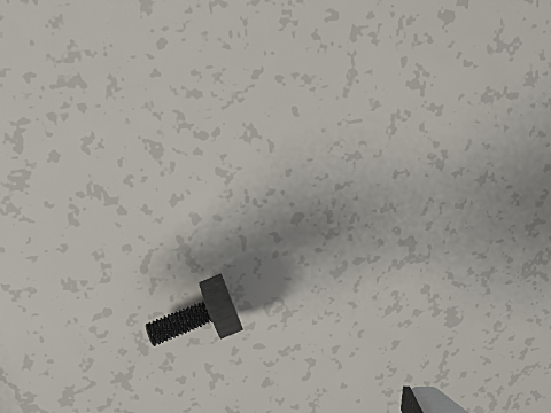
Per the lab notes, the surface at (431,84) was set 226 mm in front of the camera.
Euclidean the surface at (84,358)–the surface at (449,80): 189 mm
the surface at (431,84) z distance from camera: 226 mm
